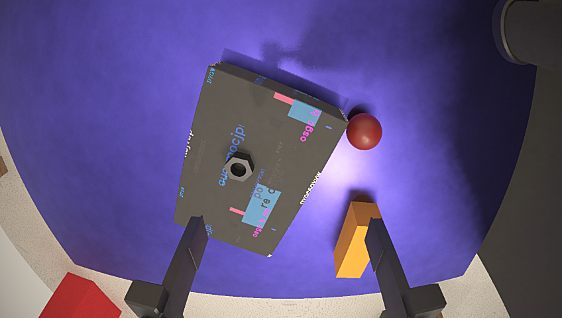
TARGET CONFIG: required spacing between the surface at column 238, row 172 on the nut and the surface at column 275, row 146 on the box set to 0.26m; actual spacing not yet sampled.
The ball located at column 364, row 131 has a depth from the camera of 0.235m.
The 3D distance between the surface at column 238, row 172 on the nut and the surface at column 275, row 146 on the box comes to 0.048m.
